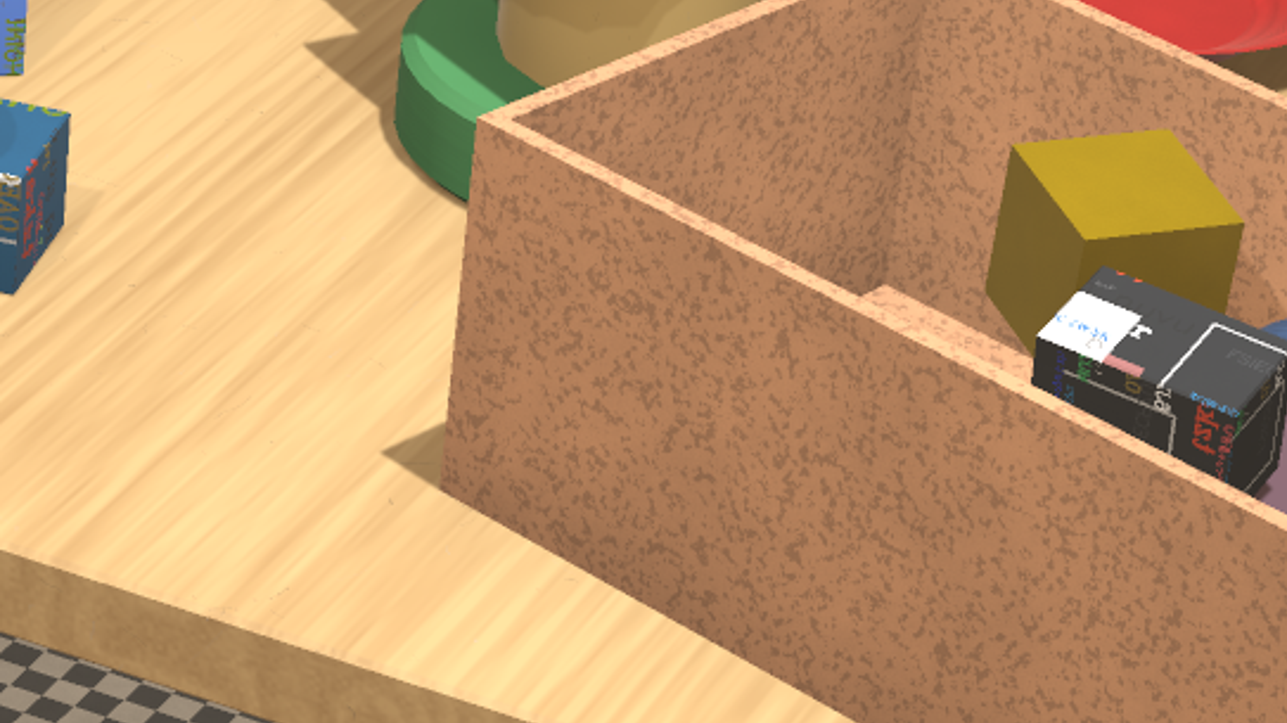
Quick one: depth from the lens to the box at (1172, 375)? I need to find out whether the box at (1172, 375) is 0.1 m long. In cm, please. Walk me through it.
True span ≈ 6.8 cm
Edge pixels: (1061, 313), (1283, 425)
Span in pixels = sqrt((1283 - 1061)^2 + (425 - 313)^2) = 249 px
Focal length ≈ 5480 px
Depth = focal length * true span / span in pixels = 5480 * 6.8 / 249 = 149.7 cm
